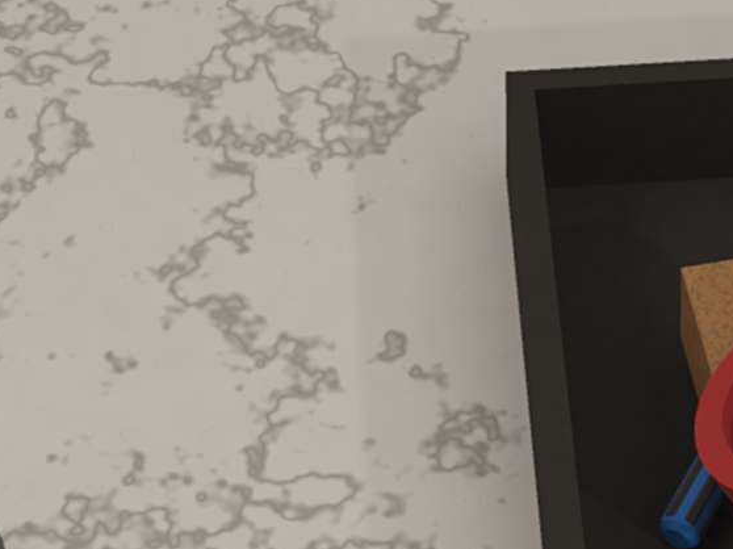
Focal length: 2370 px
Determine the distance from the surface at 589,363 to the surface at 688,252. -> roughly 3.2 inches
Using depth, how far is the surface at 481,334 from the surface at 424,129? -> roughly 5.2 inches
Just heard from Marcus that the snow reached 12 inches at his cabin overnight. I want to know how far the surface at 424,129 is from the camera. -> roughly 47 inches
